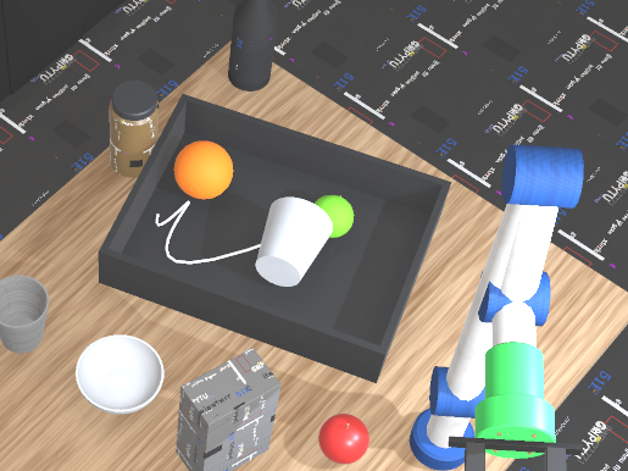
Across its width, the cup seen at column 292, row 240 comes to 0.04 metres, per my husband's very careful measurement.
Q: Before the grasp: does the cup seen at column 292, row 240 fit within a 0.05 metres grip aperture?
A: yes
